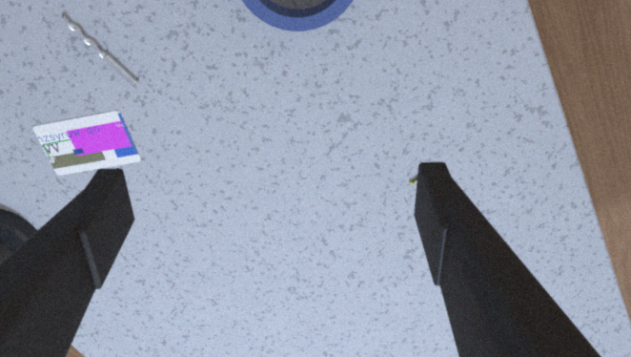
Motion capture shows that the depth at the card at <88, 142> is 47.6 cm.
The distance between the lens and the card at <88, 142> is 47.6 cm.
